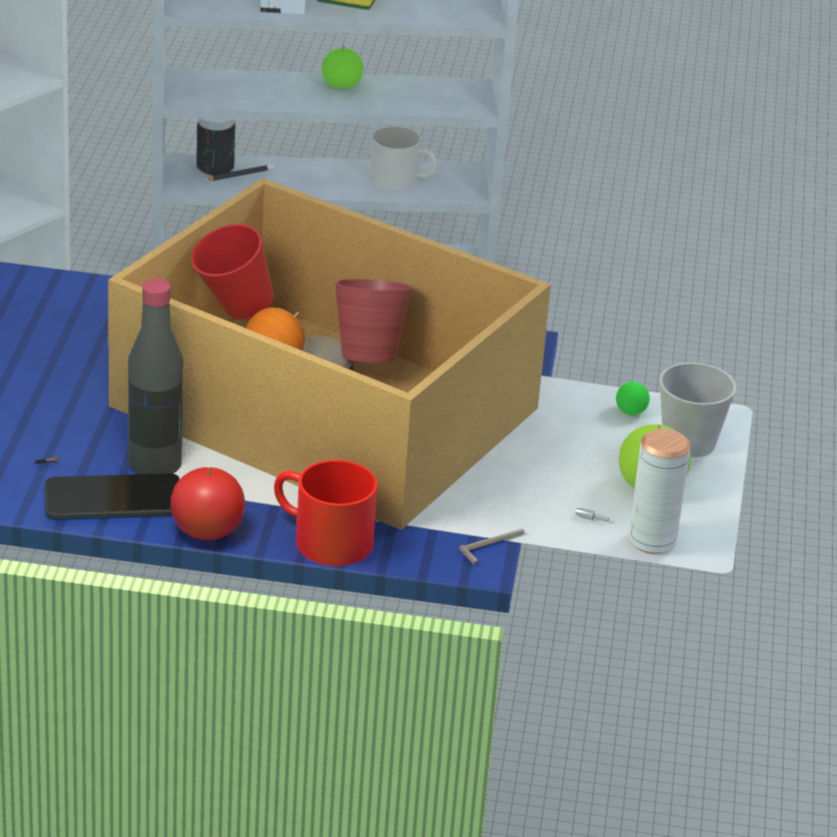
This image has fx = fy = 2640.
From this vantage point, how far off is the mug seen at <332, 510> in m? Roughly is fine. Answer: 2.8
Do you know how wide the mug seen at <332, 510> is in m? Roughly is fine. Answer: 0.1
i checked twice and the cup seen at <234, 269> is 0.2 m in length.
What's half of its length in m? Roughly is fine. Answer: 0.1
